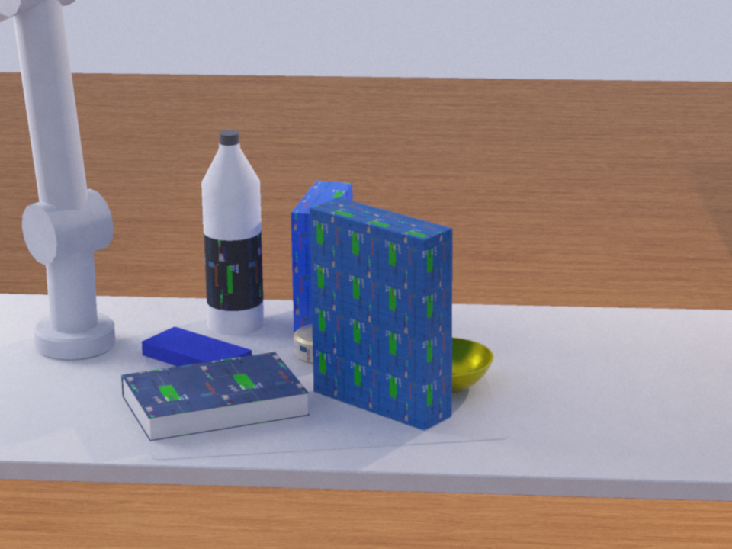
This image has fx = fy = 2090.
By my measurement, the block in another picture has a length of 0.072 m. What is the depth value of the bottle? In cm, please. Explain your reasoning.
Physical size ≈ 31.8 cm
Opposite edges: (228, 129), (236, 334)
Apparent size = √((236 − 228)² + (334 − 129)²) = 205 px
Distance = focal length × physical size / apparent size = 2090 × 31.8 / 205 = 324.2 cm
